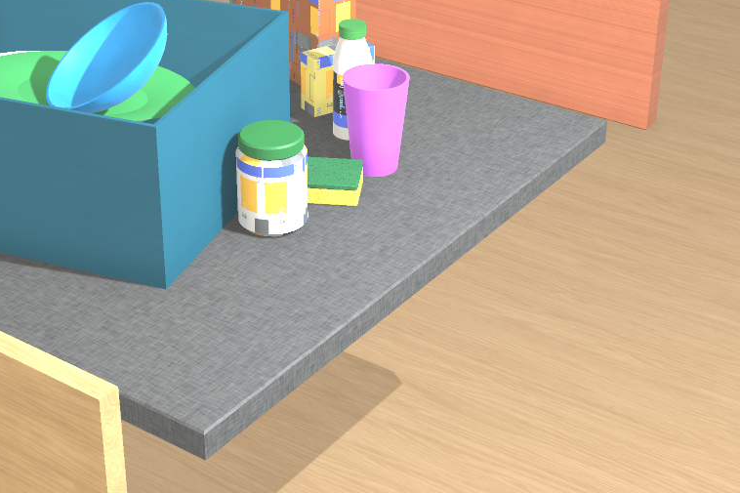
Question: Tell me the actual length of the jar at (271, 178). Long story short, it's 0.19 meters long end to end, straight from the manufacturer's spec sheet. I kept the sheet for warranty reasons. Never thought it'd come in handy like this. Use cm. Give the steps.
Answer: True size = 19.0 cm (your figure)
So the length is 19.0 cm.
